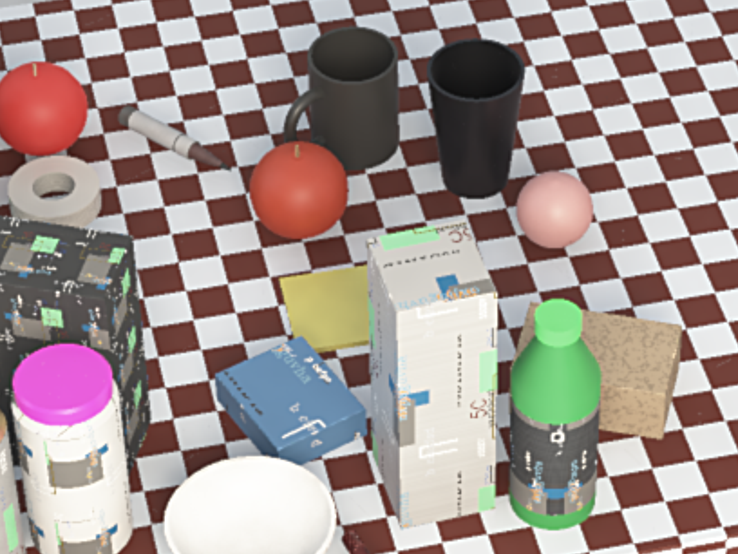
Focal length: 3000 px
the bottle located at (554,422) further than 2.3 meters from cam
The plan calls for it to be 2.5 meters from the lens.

nope

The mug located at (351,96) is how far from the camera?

2.24 meters

